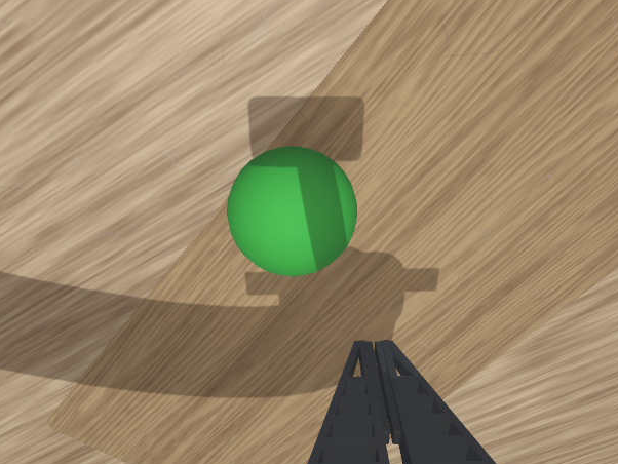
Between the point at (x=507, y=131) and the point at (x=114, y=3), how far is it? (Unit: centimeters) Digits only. 19.6
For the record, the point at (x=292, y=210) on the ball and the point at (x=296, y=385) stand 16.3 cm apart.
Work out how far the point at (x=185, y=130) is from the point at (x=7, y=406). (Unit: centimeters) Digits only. 23.6
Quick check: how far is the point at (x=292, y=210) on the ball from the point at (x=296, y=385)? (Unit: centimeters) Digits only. 16.3
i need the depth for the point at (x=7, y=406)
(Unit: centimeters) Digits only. 28.7
